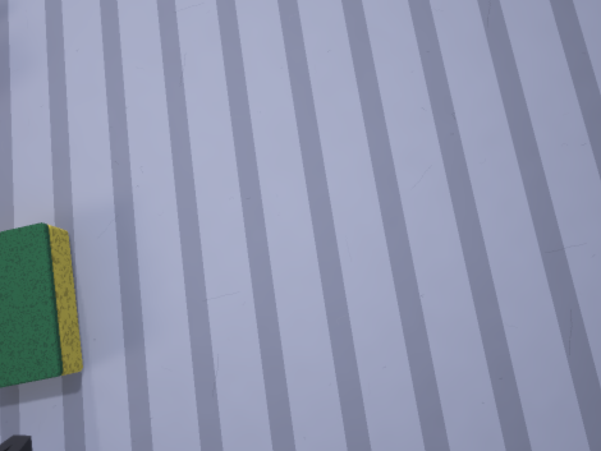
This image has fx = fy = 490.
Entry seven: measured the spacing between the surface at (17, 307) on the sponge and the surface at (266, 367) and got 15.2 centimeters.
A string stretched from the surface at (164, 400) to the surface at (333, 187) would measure 16.7 centimeters.
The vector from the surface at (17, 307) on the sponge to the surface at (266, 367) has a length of 15.2 centimeters.
